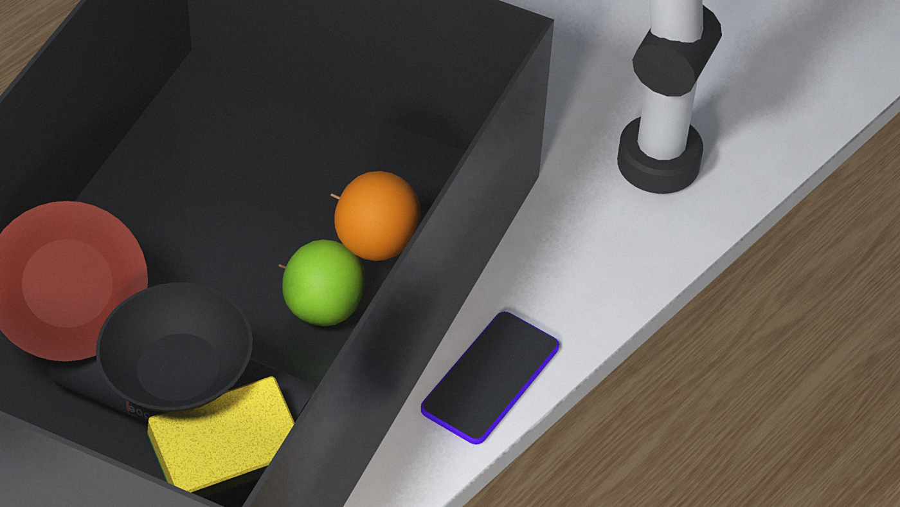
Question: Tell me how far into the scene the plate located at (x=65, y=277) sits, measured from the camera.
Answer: Its depth is about 1.86 m.

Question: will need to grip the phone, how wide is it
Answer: Probably around 0.07 m.

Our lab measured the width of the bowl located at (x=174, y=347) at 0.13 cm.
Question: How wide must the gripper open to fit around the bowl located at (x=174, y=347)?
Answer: It looks closer to 0.13 m, so I'd double-check that 0.13 cm.

